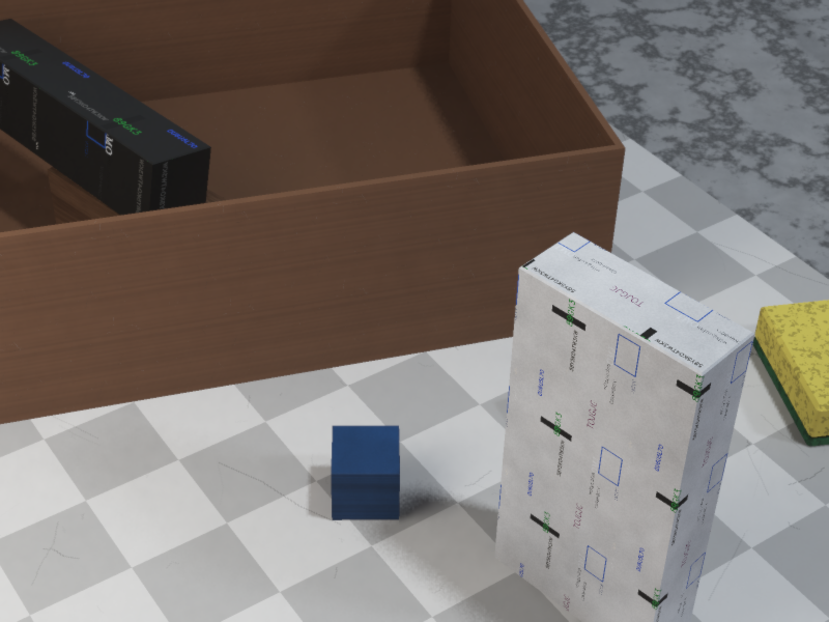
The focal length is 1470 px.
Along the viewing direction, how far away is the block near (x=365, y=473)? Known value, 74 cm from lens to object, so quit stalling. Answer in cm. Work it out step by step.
Depth: about 74.0 cm (as stated)
No estimate is needed, so the answer is 74.0 cm.
